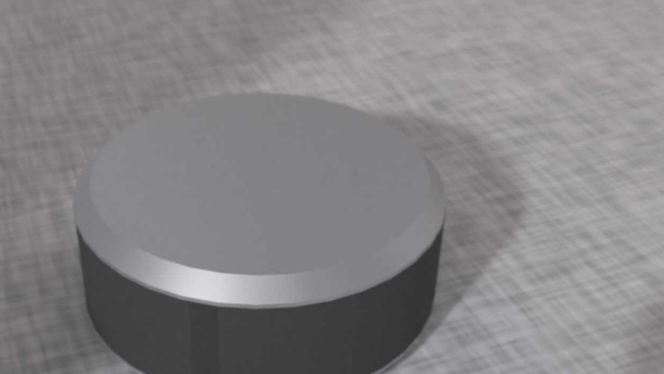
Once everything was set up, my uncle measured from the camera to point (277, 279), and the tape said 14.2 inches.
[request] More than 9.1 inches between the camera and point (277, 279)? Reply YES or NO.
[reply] YES
